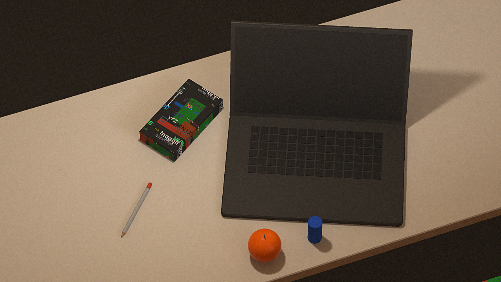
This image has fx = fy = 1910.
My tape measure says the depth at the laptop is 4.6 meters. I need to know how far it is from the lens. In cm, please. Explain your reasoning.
Depth ≈ 460.0 cm (from the question)
There's nothing to calculate: the depth is 460.0 cm.
